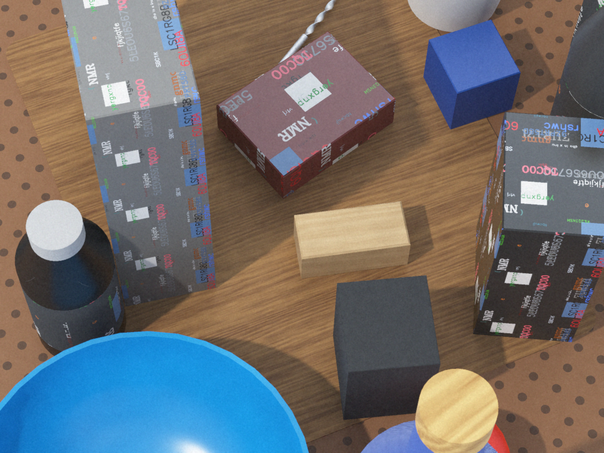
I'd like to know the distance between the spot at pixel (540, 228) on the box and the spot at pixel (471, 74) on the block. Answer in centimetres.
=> approximately 18.4 centimeters
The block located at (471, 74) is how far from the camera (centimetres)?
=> approximately 94.4 centimeters
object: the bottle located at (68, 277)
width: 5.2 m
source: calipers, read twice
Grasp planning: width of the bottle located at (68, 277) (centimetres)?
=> That 5.2 m doesn't fit this picture. I'd estimate 5.2 centimeters.
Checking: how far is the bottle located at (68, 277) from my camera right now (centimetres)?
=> approximately 81.2 centimeters
